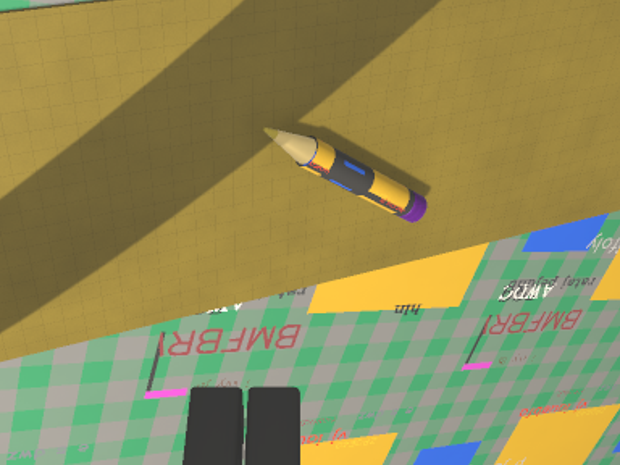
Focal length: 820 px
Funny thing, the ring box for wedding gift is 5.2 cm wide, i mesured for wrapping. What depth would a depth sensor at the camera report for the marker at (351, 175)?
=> roughly 46.6 cm
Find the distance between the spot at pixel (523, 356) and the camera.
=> roughly 68.7 cm
